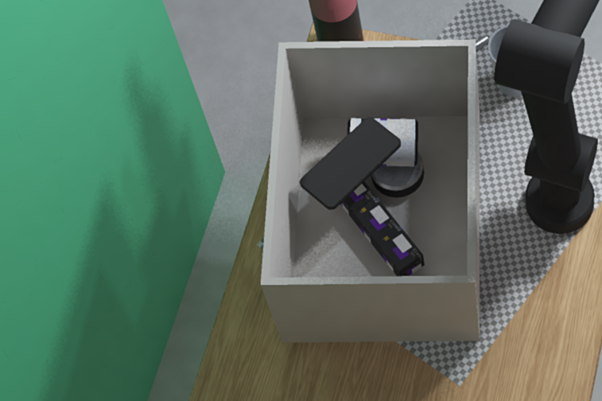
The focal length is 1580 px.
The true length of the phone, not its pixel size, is 0.5 feet.
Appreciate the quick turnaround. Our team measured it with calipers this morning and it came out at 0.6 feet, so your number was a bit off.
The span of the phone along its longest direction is 0.6 feet.
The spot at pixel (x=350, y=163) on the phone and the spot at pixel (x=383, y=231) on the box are 0.5 feet apart.
